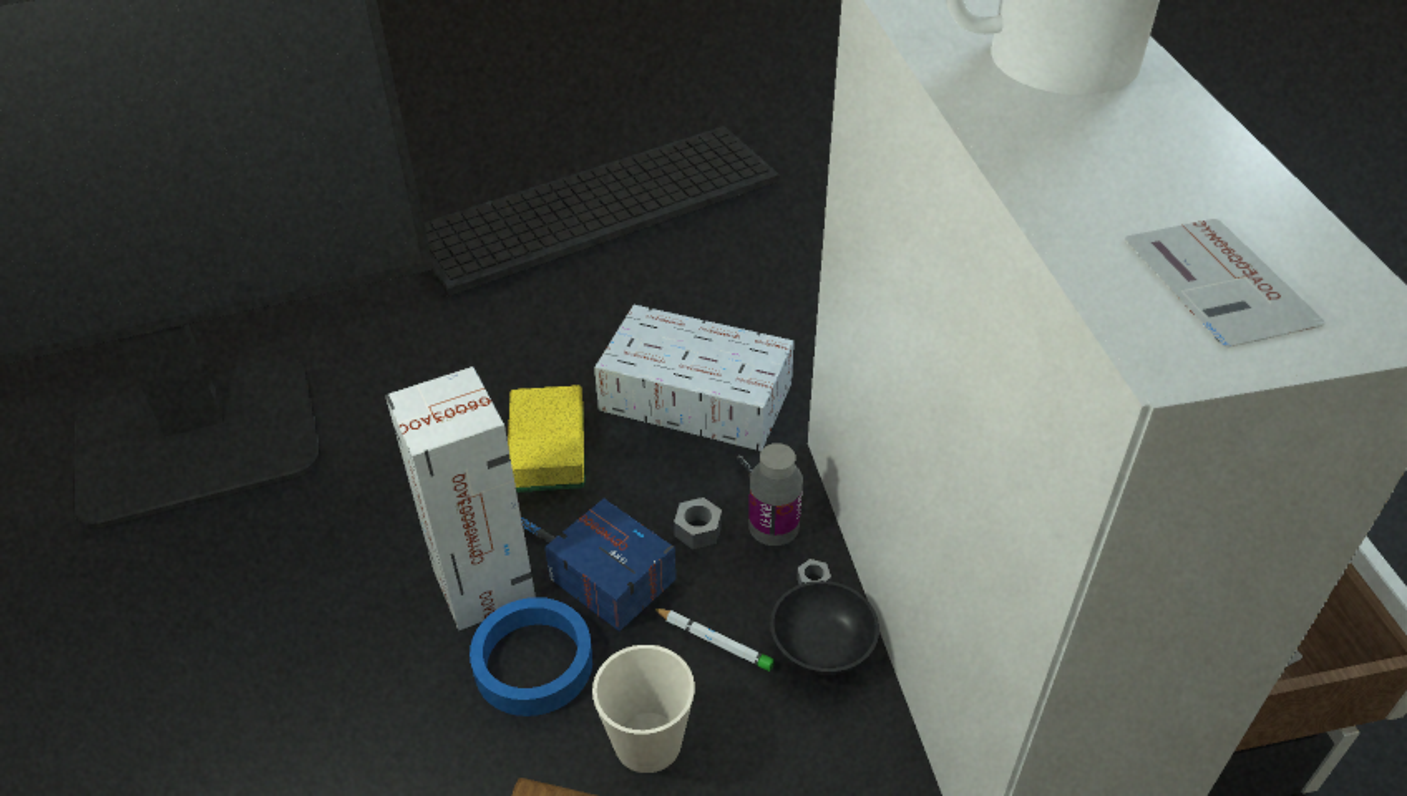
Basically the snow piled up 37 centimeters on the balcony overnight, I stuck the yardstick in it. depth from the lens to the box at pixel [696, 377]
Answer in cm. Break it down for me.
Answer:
Real size ≈ 17.8 cm
Edge pixels: (605, 352), (783, 397)
Size in pixels = √((783 − 605)² + (397 − 352)²) = 184 px
Focal length ≈ 1170 px
Depth = focal length × real size ÷ size in pixels = 1170 × 17.8 ÷ 184 = 113.2 cm
